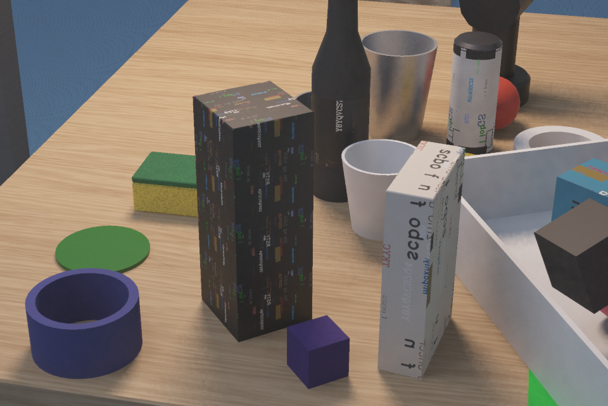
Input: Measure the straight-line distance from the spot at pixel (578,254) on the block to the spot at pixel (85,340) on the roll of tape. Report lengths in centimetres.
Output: I'd say 38.9 centimeters.
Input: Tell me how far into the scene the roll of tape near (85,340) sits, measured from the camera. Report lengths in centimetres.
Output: Maybe 86.9 centimeters.
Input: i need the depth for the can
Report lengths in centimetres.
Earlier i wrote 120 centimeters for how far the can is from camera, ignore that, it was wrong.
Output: That's 121 centimeters.
